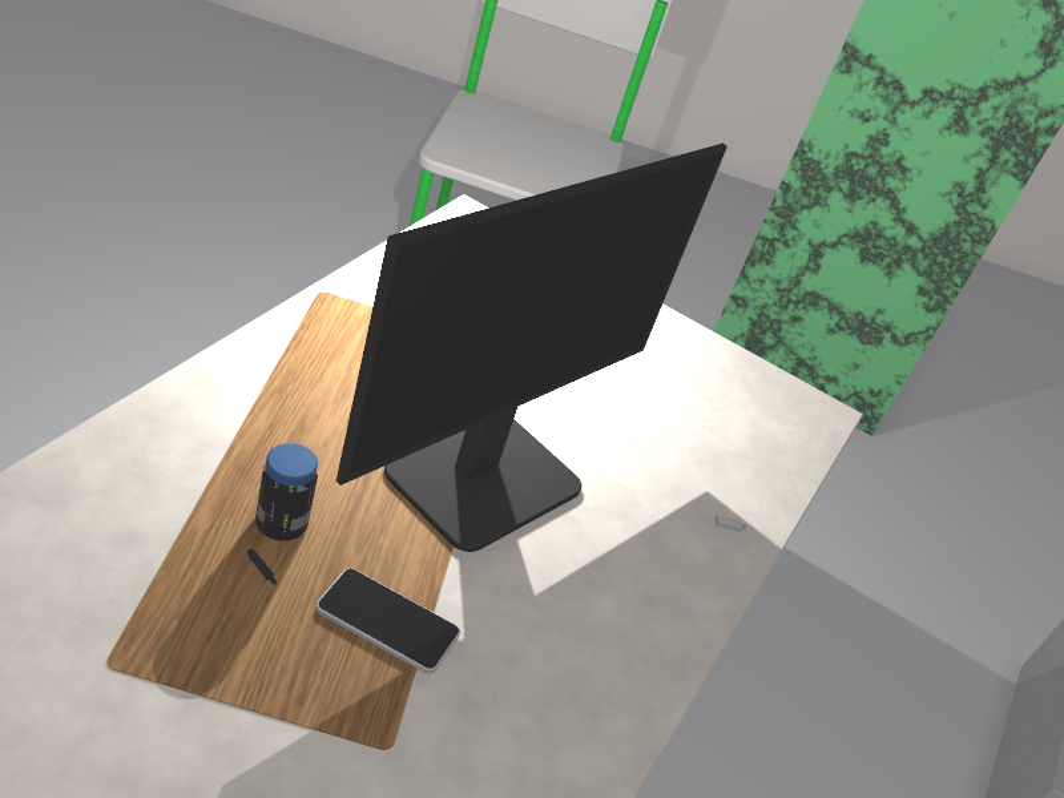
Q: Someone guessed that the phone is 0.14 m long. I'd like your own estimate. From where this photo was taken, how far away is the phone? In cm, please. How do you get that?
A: True size ≈ 14.8 cm
Edges: (330, 587), (447, 652)
Size in the image = sqrt((447 - 330)^2 + (652 - 587)^2) = 134 px
Focal length ≈ 1140 px
Distance = focal length * true size / size in the image = 1140 * 14.8 / 134 = 125.9 cm
